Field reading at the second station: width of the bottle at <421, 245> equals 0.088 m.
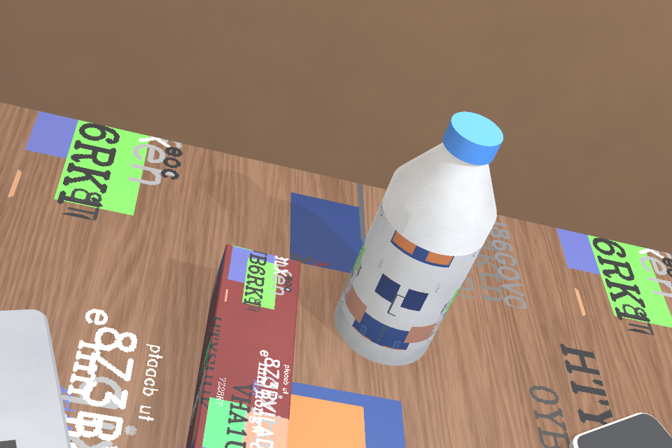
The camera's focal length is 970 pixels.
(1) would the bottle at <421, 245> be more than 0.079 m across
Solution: Yes
